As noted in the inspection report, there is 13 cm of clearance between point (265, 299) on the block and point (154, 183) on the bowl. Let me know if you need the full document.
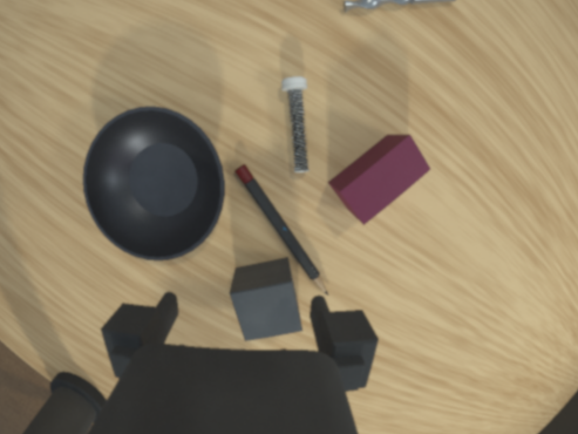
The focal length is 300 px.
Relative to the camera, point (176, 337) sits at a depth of 27.1 cm.
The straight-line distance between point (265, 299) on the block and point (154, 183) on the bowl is 13 cm.
